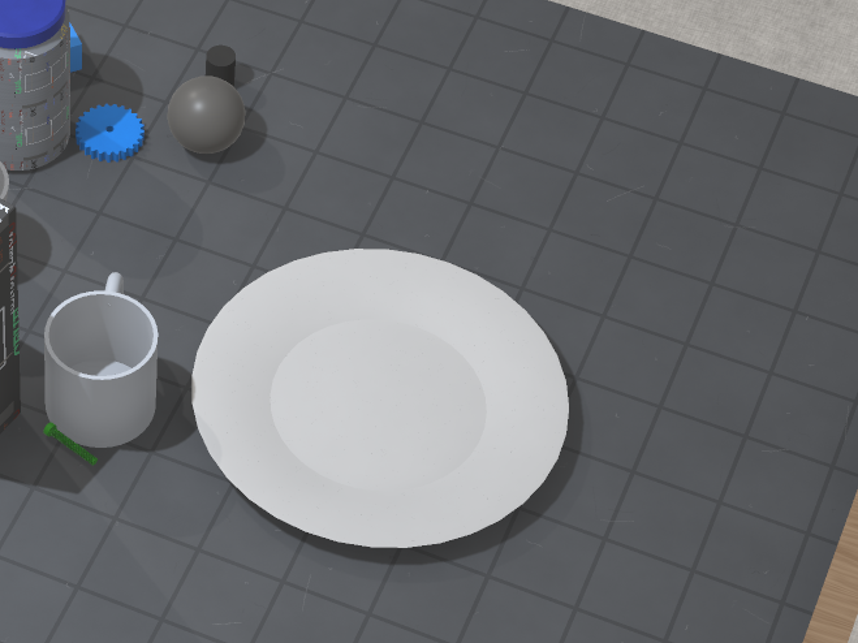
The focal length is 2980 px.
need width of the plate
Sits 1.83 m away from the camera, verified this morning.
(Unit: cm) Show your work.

Depth = 183.0 cm (given)
Endpoints: (193, 398), (567, 398)
Apparent size = 567 - 193 = 374 px
Actual size = depth * apparent size / focal length = 183.0 * 374 / 2980 = 23.0 cm
